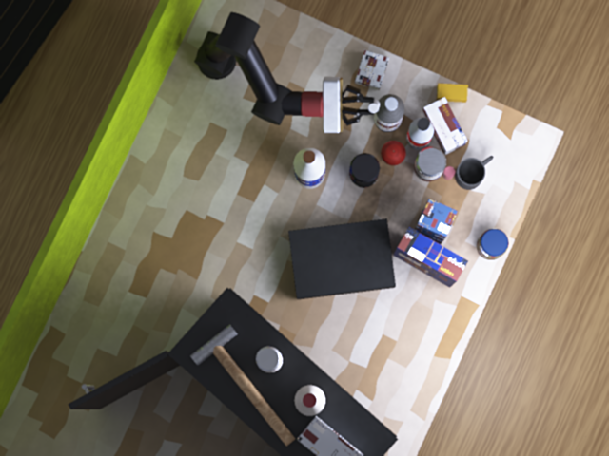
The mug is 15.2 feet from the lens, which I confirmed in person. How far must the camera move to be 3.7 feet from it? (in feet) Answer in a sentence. It works out to 11.5 feet.
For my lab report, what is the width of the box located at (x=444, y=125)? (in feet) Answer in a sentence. In reality, the box located at (x=444, y=125) is 0.2 feet wide.
